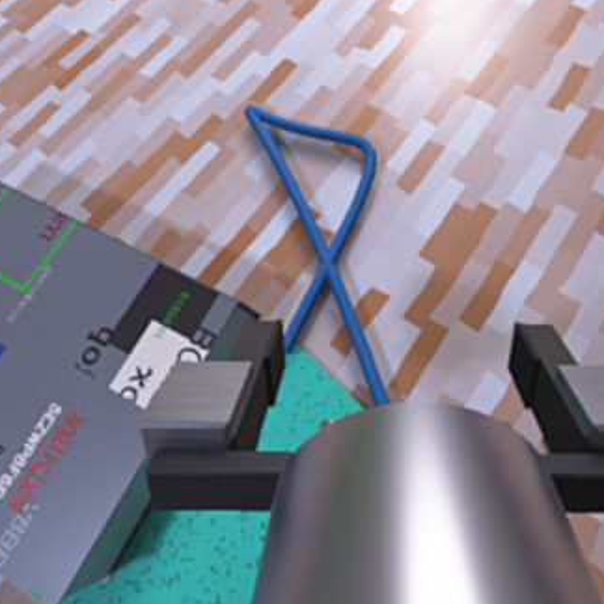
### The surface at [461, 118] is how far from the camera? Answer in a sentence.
The surface at [461, 118] has a depth from the camera of 226mm.

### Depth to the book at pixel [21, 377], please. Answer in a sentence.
The depth at the book at pixel [21, 377] is 211mm.

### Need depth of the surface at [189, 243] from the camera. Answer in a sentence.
The depth of the surface at [189, 243] is 247mm.

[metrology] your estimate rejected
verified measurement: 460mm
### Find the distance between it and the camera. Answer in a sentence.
The range from the camera to the surface at [189, 243] is 460mm.

